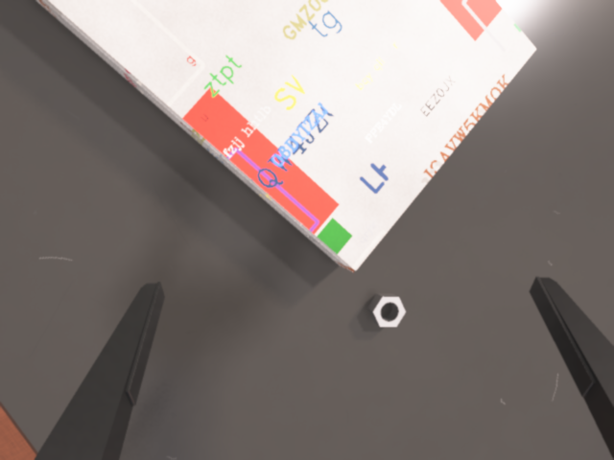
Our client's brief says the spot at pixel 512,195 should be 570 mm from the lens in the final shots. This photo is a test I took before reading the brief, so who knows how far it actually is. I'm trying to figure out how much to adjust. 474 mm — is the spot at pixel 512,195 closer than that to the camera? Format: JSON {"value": true}
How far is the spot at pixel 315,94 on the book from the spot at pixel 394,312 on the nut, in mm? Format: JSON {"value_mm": 97}
